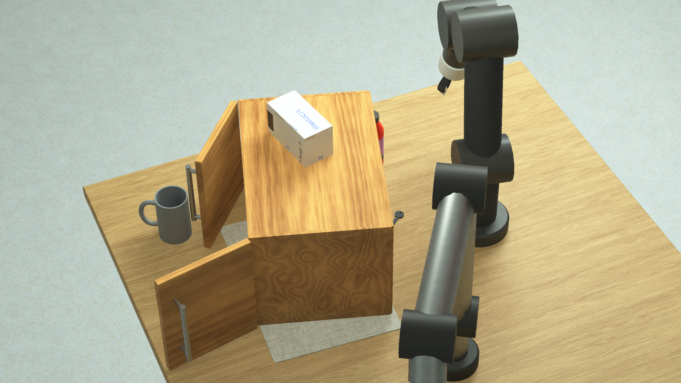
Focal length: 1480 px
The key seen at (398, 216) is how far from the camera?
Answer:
3.08 m
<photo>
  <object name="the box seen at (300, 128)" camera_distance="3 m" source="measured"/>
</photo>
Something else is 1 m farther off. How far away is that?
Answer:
4 m
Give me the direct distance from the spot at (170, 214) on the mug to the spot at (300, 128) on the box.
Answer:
0.38 m
